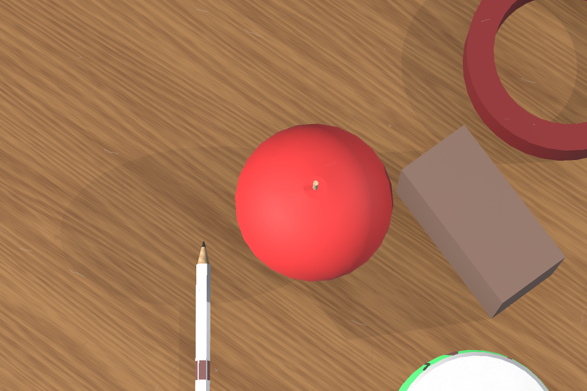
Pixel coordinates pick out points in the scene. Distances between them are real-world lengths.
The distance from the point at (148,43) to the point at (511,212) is 21.7 centimeters.
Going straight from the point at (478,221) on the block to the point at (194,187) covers 15.5 centimeters.
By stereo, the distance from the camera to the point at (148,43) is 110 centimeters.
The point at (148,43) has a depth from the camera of 110 centimeters.
